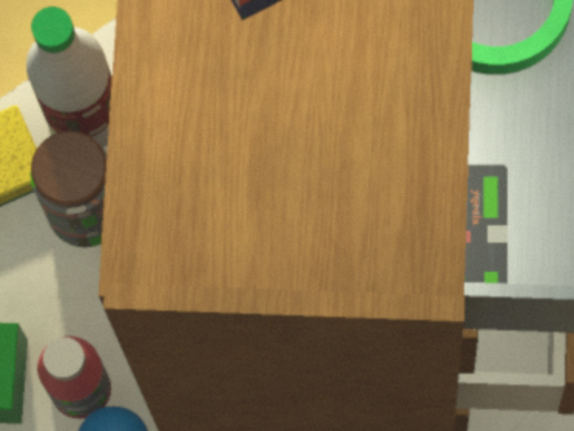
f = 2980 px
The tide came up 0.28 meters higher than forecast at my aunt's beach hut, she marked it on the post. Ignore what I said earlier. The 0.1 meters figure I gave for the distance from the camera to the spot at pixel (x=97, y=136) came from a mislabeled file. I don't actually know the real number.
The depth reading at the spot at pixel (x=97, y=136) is 2.3 meters.
